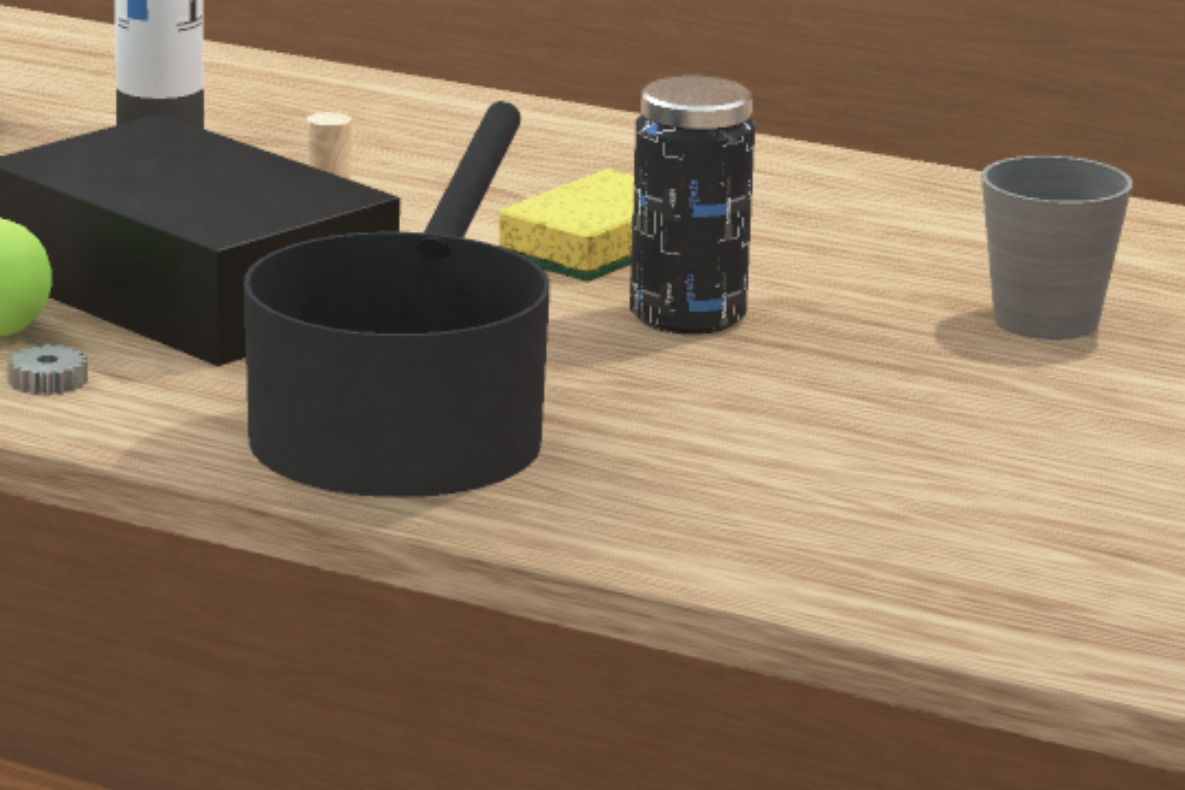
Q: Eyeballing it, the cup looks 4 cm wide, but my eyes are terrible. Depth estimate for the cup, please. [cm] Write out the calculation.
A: Physical size ≈ 7.5 cm
Edge pixels: (988, 247), (1115, 247)
Size in the image = 1115 − 988 = 127 px
Focal length ≈ 4060 px
Distance = focal length × physical size ÷ size in the image = 4060 × 7.5 ÷ 127 = 239.8 cm
